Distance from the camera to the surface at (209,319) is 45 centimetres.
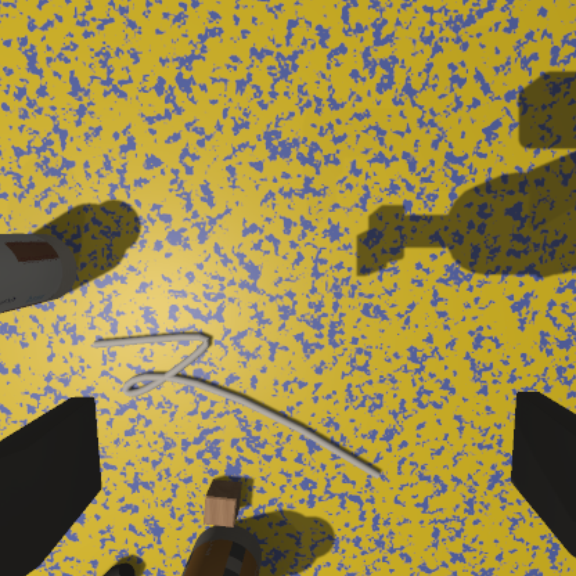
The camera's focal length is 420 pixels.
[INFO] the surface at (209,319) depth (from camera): 45 centimetres
